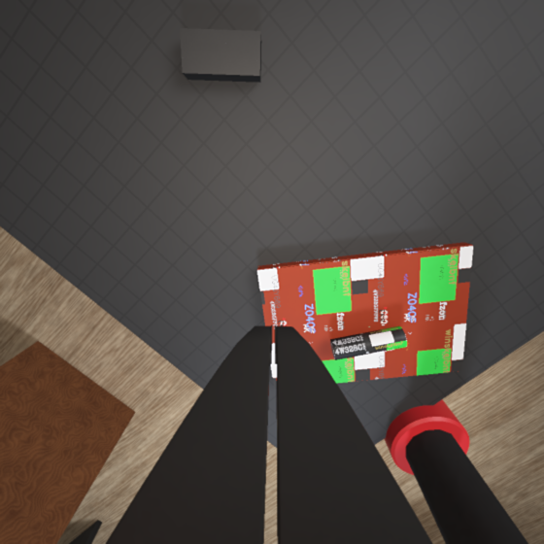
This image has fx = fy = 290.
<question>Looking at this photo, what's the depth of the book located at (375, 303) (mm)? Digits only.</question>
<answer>284</answer>
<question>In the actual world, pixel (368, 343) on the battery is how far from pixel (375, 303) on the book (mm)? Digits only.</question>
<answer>40</answer>
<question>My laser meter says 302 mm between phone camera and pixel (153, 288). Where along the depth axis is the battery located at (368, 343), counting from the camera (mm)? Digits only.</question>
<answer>283</answer>
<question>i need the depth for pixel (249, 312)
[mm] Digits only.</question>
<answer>310</answer>
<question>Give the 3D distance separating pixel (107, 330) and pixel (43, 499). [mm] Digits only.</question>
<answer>646</answer>
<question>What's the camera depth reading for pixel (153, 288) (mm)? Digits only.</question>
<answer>302</answer>
